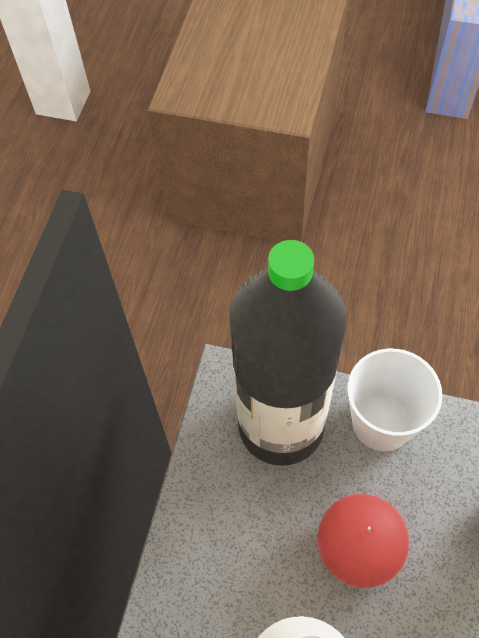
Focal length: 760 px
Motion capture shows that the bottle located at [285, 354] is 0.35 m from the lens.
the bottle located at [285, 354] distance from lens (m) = 0.35
